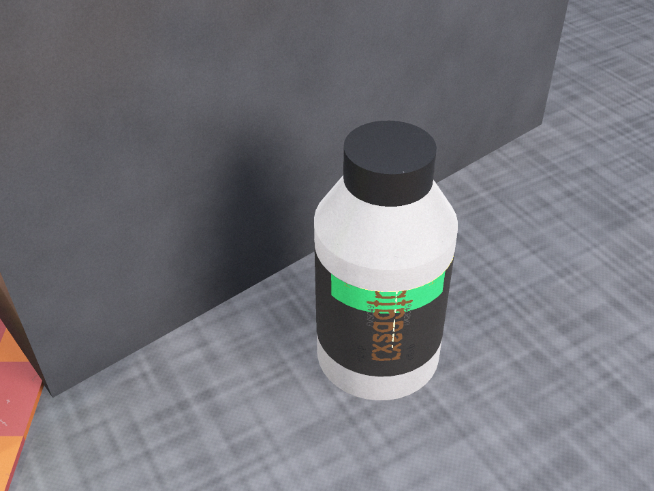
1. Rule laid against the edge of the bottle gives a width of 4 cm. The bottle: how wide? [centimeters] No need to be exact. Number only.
4
